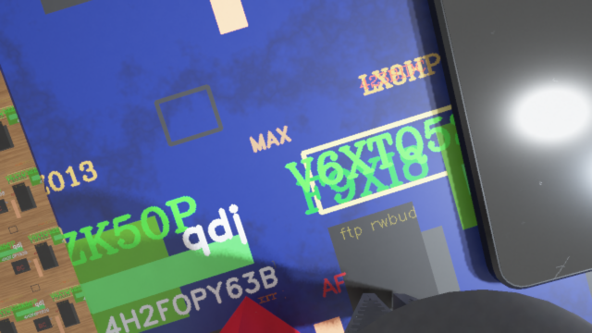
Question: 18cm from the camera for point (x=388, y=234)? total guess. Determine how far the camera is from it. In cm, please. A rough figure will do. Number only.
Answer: 15

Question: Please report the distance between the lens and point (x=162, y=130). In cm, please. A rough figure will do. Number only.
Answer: 14

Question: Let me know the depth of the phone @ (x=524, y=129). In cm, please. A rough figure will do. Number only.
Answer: 14

